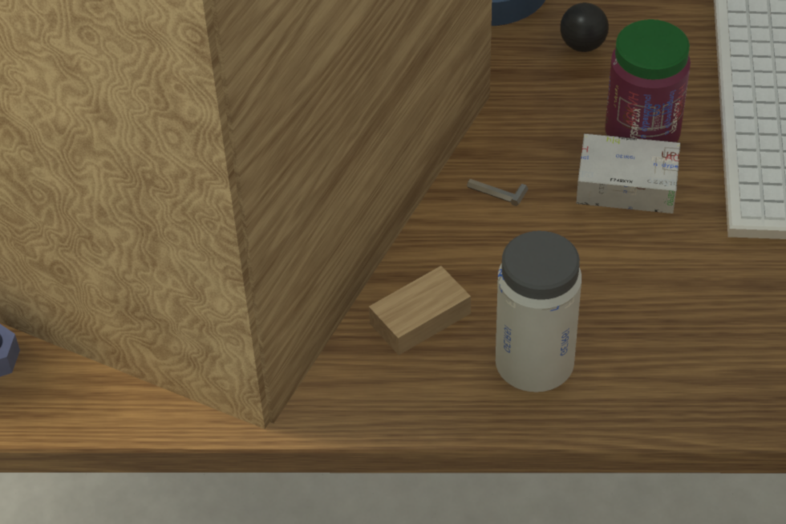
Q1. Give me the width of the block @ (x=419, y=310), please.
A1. 0.04 meters.

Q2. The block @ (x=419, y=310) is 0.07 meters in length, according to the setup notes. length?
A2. 0.07 meters.

